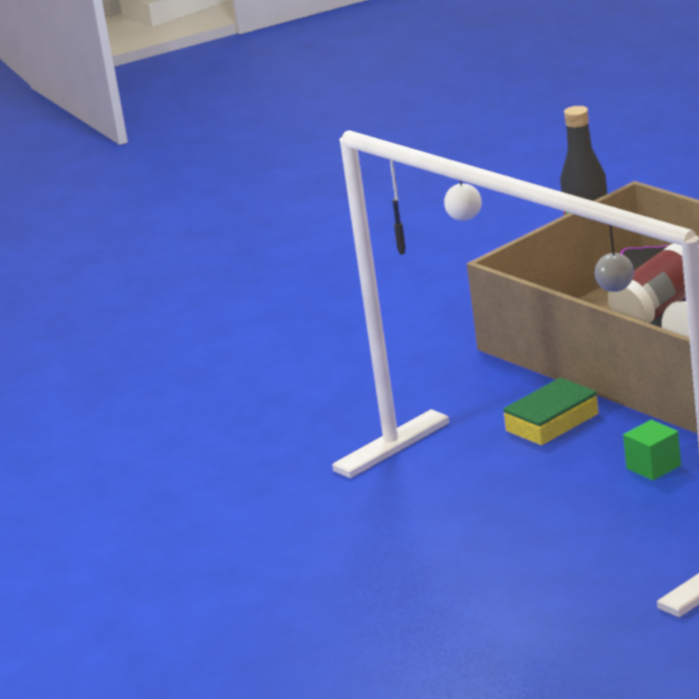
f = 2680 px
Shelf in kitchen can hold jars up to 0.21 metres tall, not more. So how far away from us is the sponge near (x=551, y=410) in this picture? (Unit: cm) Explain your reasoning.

Physical size: about 10.9 cm
Edge pixels: (511, 432), (591, 389)
Size in pixels = sqrt((591 - 511)^2 + (432 - 389)^2) = 91 px
Depth = focal length * physical size / size in pixels = 2680 * 10.9 / 91 = 321.0 cm
